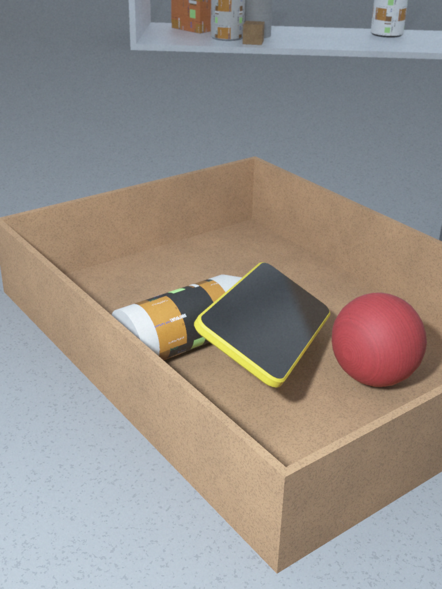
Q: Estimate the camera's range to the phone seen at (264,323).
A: ~571 mm.
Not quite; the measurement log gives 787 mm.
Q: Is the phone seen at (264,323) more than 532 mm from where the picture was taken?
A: Yes.
